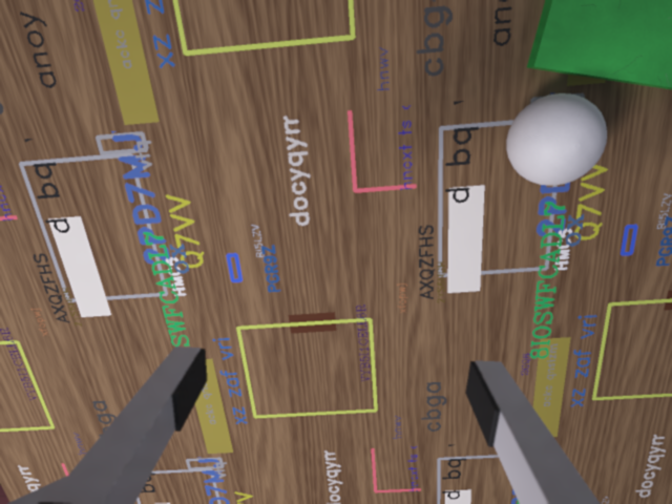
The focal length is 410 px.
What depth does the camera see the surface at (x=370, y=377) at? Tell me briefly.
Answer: Its depth is about 25.9 cm.
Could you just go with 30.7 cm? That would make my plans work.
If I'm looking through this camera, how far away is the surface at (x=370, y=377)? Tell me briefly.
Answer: Somewhere near 25.9 cm.
